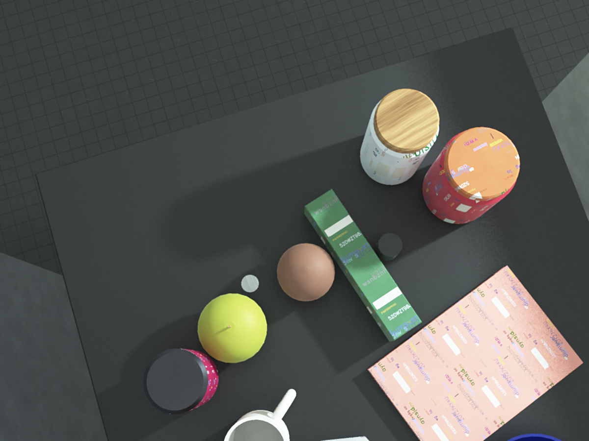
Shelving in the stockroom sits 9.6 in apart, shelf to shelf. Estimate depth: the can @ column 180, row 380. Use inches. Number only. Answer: 31.6
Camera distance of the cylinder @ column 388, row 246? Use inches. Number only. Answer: 36
